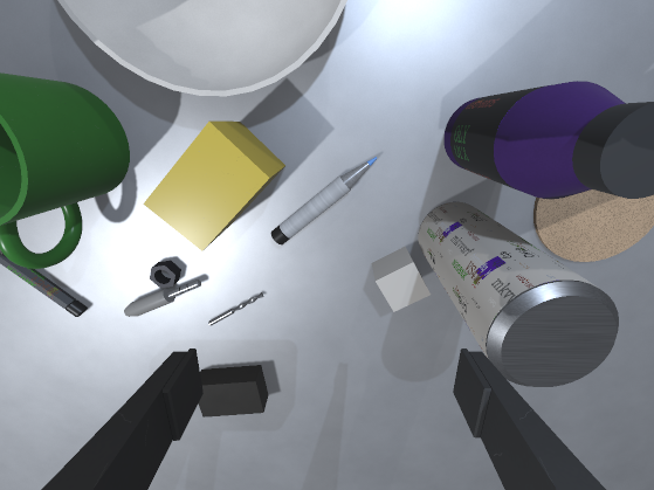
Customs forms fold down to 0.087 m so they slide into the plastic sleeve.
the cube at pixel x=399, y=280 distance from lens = 0.227 m
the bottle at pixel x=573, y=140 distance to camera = 0.108 m
